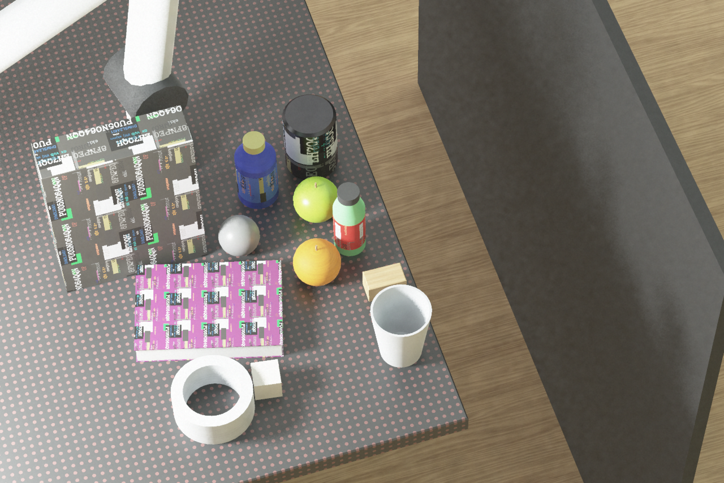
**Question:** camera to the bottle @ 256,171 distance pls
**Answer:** 305 centimetres, roughly.

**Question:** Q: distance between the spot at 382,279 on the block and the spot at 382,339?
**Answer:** Around 12 centimetres, point to point.

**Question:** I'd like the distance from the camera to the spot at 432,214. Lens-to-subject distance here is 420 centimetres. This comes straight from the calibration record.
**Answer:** That's 420 centimetres.

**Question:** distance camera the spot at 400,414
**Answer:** It's 293 centimetres away.

